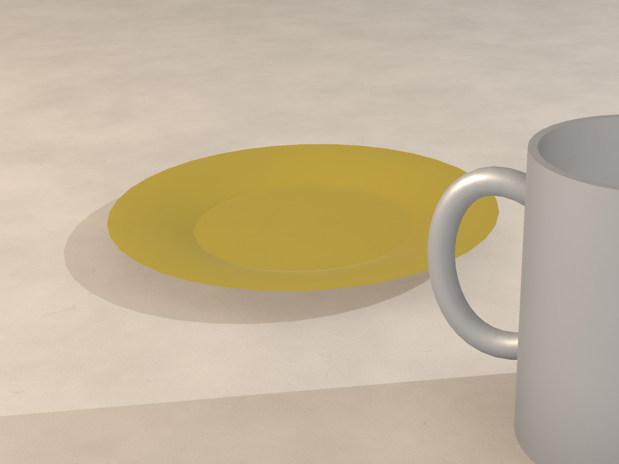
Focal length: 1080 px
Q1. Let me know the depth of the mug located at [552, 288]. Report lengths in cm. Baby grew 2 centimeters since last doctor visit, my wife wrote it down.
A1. 33.3 centimeters

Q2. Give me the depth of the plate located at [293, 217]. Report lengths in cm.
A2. 55.8 centimeters

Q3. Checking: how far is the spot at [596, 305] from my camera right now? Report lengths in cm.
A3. 32.2 centimeters

